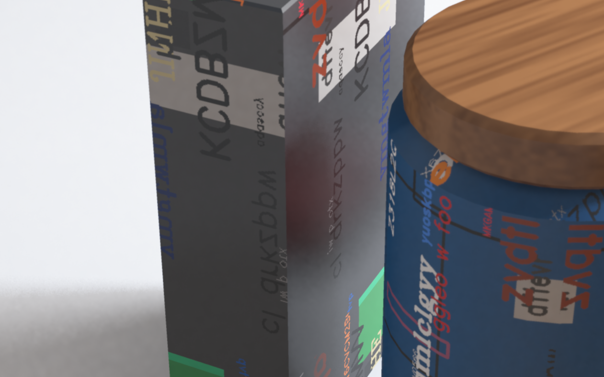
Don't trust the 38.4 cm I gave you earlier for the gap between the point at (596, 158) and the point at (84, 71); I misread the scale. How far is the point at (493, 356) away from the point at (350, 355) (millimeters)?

~113 millimeters

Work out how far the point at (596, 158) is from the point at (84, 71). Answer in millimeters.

~378 millimeters

